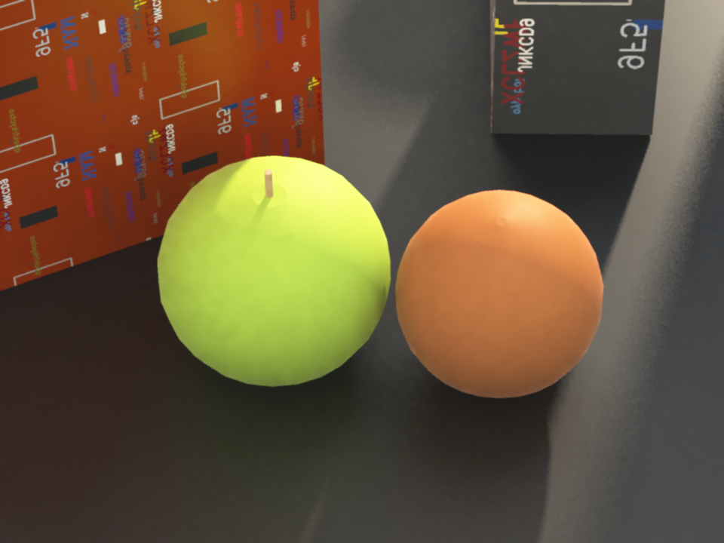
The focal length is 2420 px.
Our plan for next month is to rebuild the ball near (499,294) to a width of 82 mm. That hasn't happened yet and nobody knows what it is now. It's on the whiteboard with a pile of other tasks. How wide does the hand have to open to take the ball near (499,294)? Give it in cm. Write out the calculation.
Distance ≈ 76.7 cm
Opposite edges: (396, 285), (602, 302)
Apparent size = √((602 - 396)² + (302 - 285)²) = 207 px
Actual size = distance × apparent size / focal length = 76.7 × 207 / 2420 = 6.6 cm
